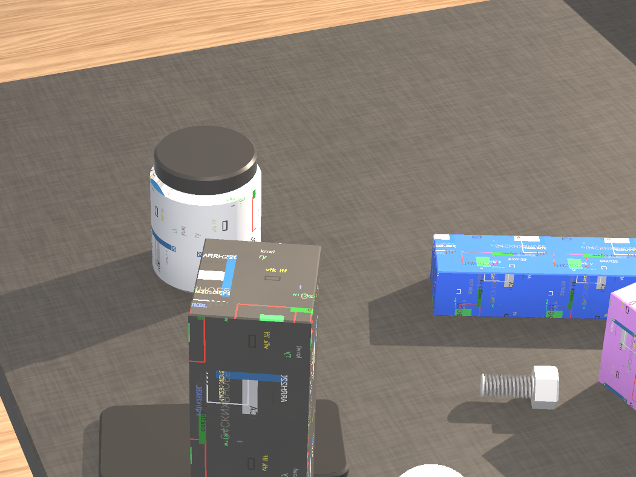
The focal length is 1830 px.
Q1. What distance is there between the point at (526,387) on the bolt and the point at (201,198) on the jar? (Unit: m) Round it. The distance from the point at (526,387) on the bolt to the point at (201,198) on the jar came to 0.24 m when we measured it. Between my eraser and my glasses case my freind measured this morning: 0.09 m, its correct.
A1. 0.24 m.

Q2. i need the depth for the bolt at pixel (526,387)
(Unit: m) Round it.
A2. Around 1.13 m.

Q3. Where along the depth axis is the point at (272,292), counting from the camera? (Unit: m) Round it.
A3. Around 0.92 m.

